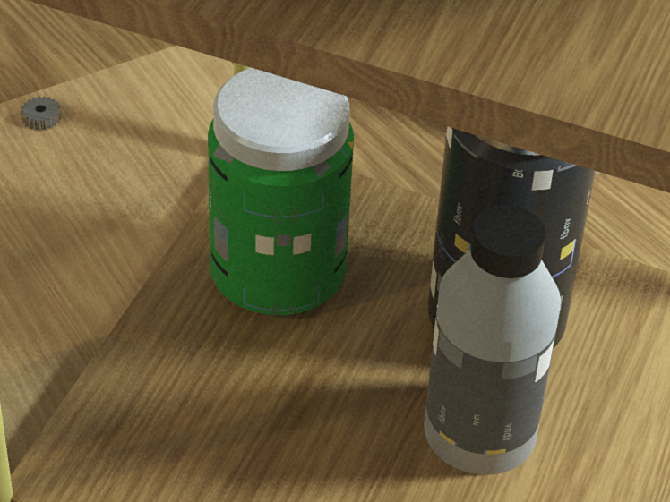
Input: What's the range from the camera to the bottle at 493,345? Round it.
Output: 72 cm.
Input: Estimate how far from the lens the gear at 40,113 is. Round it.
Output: 98 cm.
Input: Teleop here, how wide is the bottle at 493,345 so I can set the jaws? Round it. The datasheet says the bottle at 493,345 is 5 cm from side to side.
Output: 5 cm.
